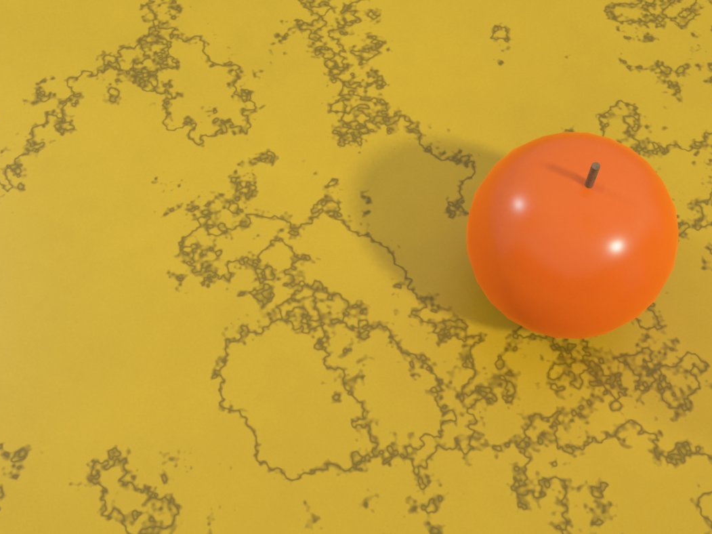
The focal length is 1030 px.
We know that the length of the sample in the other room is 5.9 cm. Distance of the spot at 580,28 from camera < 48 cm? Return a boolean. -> true
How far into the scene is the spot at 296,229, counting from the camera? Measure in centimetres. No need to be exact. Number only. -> 37
